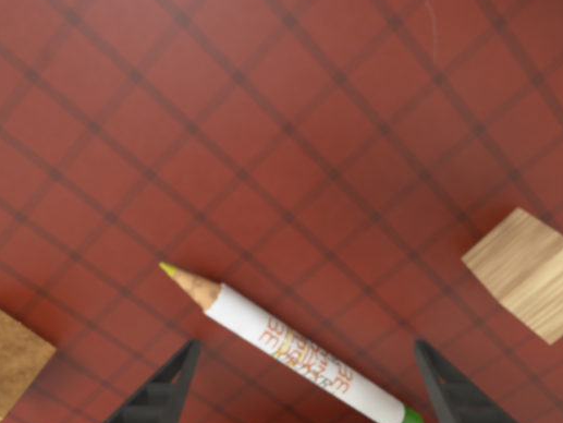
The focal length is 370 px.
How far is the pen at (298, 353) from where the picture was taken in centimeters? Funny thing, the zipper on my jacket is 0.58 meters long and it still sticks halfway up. Approximately 10.8 cm
